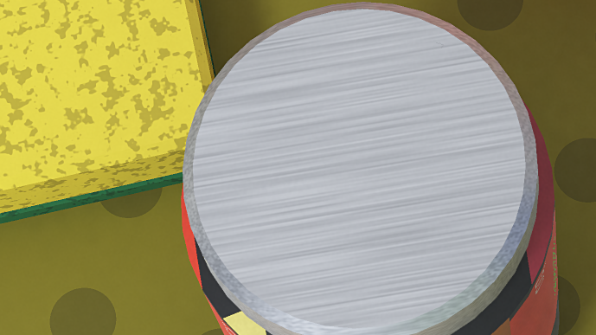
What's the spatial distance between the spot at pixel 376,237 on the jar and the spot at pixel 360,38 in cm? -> About 3.5 centimeters.
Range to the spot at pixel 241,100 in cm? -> About 51 centimeters.
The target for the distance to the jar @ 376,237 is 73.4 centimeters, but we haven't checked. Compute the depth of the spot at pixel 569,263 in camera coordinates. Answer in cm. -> About 61.3 centimeters.
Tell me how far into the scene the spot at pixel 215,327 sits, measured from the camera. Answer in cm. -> About 61.6 centimeters.
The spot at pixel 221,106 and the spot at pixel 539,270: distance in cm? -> About 6.2 centimeters.
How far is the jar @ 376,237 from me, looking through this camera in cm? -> About 50.1 centimeters.
